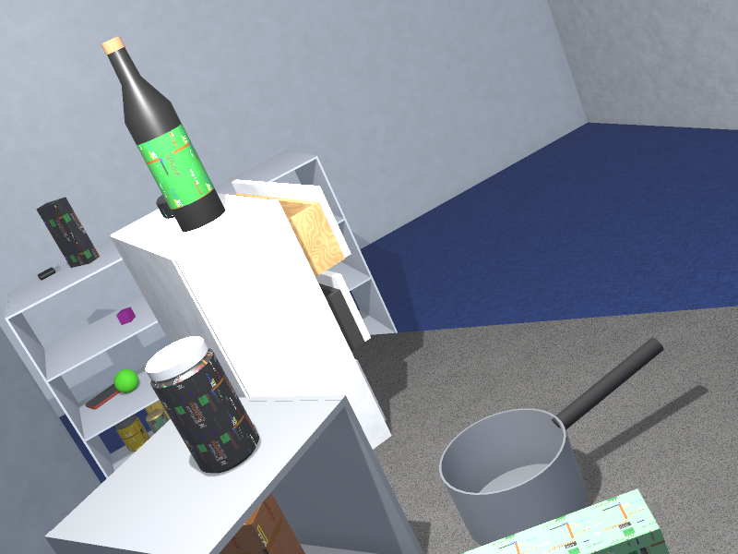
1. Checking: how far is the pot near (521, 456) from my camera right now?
Approximately 1194mm.
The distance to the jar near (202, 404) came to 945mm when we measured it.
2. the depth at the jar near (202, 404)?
945mm.
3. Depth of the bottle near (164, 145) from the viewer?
Approximately 1280mm.
